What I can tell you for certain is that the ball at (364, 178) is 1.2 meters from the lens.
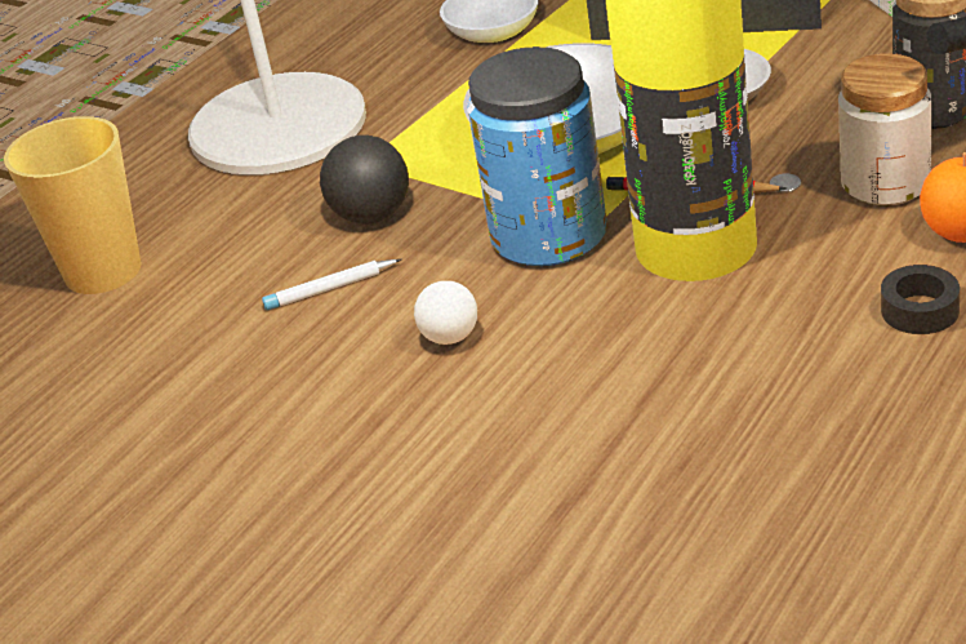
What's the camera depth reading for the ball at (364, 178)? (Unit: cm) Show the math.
Distance from the camera = 120.0 cm, as given
There's nothing to calculate: the depth is 120.0 cm.
